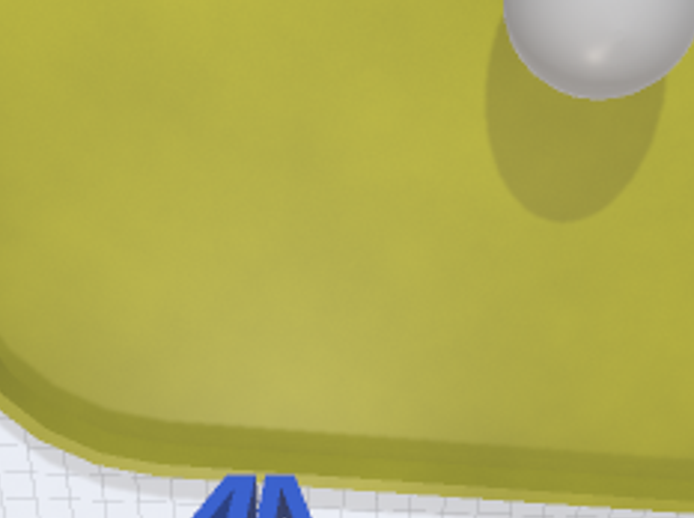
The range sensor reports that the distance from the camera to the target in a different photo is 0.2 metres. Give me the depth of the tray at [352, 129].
0.275 metres

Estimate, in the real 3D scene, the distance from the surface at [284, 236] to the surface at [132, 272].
0.043 metres

